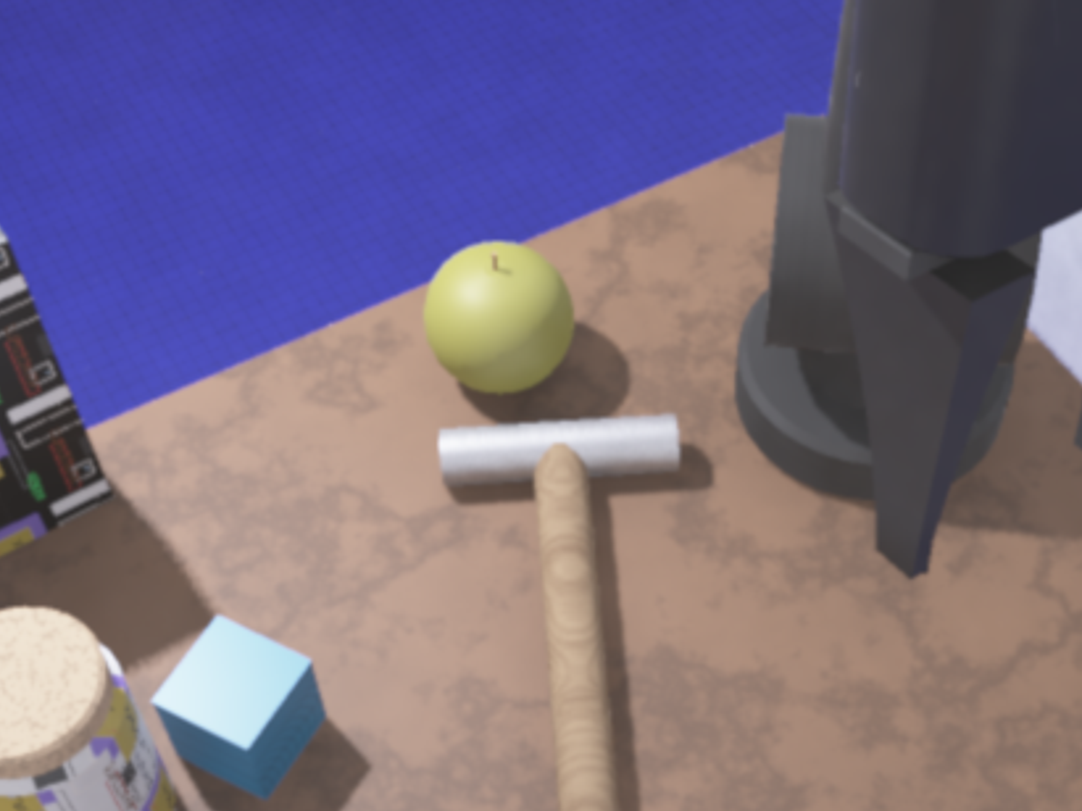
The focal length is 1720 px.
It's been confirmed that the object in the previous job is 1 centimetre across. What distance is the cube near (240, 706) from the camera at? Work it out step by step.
Actual size ≈ 6.2 cm
Opposite edges: (182, 663), (302, 748)
Size in the image = √((302 − 182)² + (748 − 663)²) = 147 px
Distance = focal length × actual size ÷ size in the image = 1720 × 6.2 ÷ 147 = 72.5 cm
